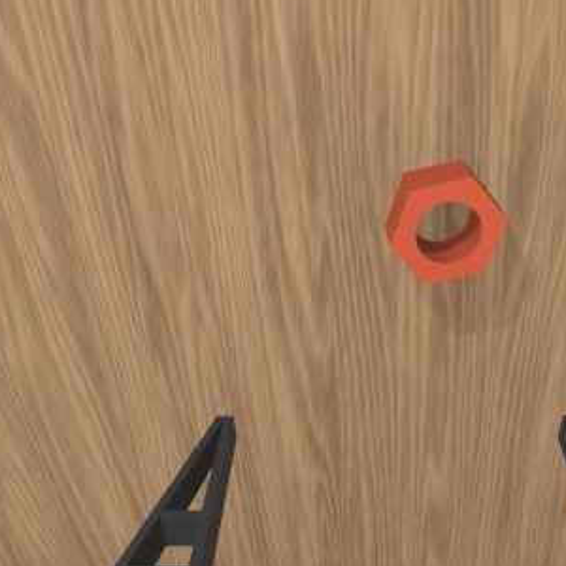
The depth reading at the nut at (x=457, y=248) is 9.7 inches.
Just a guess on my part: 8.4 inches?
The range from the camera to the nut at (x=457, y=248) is 9.7 inches.
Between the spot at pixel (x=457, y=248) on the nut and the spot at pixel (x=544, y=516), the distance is 7.1 inches.
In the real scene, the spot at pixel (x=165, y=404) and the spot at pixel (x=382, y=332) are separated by 4.2 inches, point to point.
